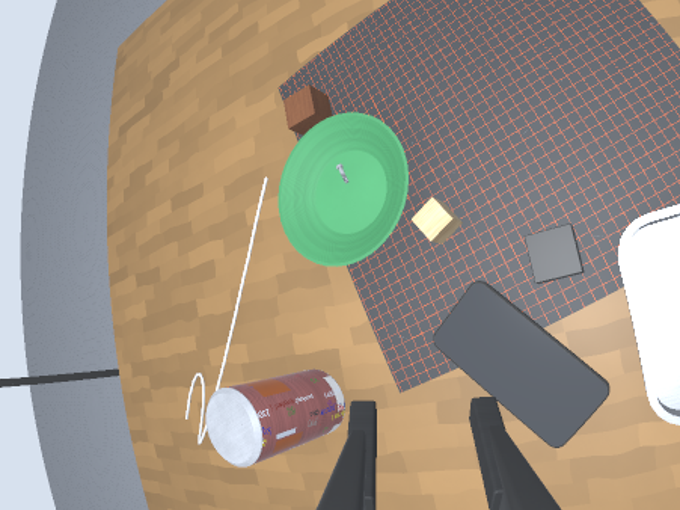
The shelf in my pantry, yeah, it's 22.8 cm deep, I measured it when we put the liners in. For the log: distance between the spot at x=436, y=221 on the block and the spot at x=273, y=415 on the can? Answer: About 20 cm.
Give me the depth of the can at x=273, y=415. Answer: The can at x=273, y=415 sits about 33.7 cm away.
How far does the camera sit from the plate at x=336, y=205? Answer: The depth is 43.3 cm.
